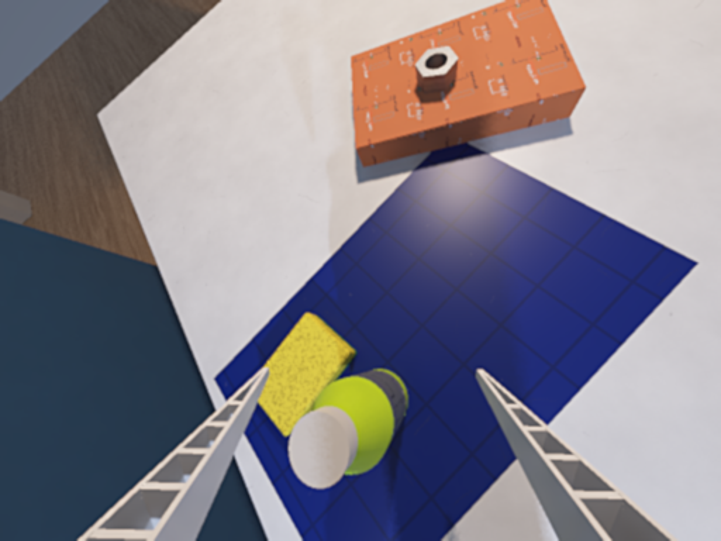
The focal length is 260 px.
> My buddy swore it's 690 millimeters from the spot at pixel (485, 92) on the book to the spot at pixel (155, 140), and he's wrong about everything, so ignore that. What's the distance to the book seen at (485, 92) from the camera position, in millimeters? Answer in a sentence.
The distance from the camera to the book seen at (485, 92) is 272 millimeters.
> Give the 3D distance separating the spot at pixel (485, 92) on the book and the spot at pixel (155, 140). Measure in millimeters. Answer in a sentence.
The spot at pixel (485, 92) on the book and the spot at pixel (155, 140) are 560 millimeters apart.
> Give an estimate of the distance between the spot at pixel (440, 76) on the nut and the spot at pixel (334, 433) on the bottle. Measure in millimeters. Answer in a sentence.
Going straight from the spot at pixel (440, 76) on the nut to the spot at pixel (334, 433) on the bottle covers 334 millimeters.
